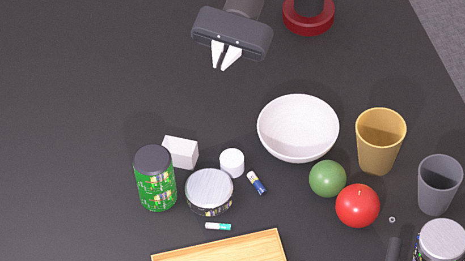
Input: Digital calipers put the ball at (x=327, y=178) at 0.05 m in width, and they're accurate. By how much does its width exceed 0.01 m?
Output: That would be 0.04 m.
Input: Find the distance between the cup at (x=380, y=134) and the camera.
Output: The camera is 1.37 m from the cup at (x=380, y=134).
